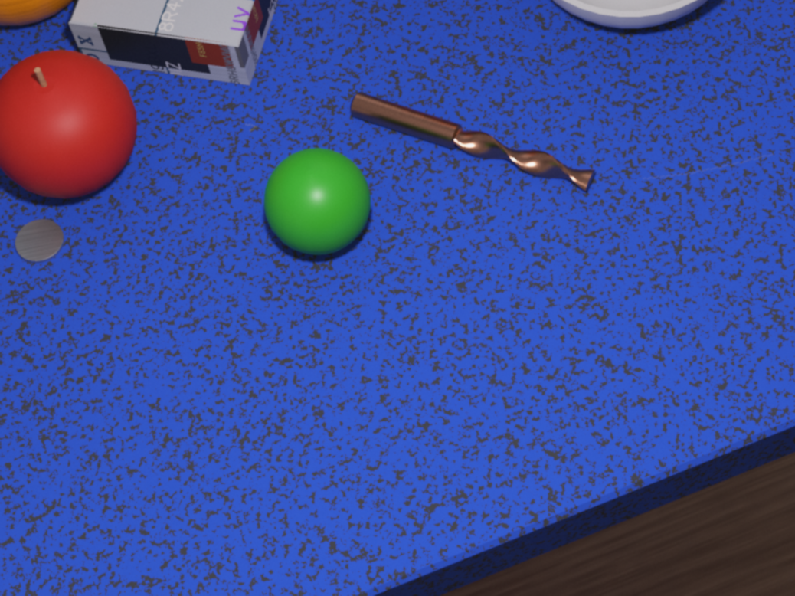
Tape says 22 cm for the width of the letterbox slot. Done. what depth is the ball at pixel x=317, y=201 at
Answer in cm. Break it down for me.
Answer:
True size ≈ 4.2 cm
Edges: (279, 238), (354, 164)
Apparent size = √((354 - 279)² + (238 - 164)²) = 105 px
Focal length ≈ 1950 px
Distance from the camera = focal length · true size / apparent size = 1950 · 4.2 / 105 = 78.0 cm
